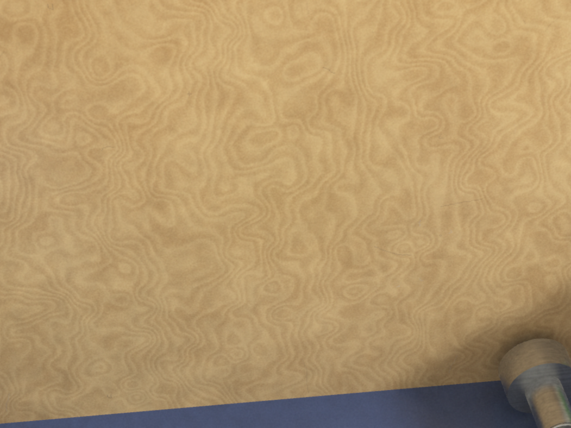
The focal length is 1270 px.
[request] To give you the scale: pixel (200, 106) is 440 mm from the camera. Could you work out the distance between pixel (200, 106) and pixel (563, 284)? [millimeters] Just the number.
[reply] 174
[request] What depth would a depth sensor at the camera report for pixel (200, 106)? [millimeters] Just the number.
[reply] 440
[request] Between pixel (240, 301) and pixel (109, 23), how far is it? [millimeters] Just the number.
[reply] 136
